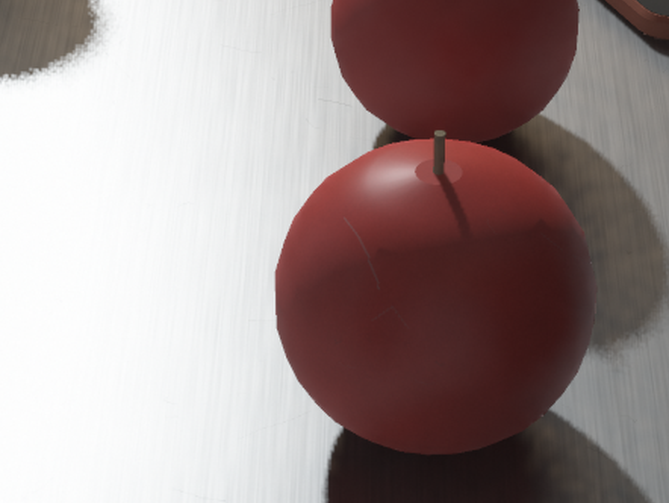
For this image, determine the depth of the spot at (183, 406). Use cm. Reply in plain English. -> I'd say 62.5 cm.
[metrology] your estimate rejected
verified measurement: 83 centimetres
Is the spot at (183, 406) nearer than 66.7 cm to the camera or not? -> no
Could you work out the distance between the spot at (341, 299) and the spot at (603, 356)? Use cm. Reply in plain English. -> I get 12.5 cm.
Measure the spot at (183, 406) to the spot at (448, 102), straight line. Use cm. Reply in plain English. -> I get 15.7 cm.
